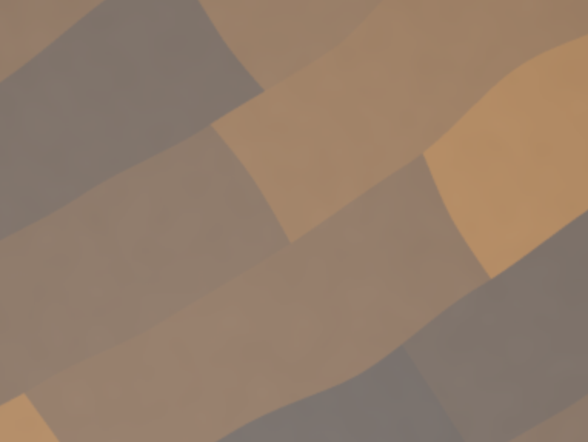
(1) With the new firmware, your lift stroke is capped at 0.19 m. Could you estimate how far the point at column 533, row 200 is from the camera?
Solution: 0.186 m or so.
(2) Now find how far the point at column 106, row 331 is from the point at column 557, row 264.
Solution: Straight line: 0.1 m.
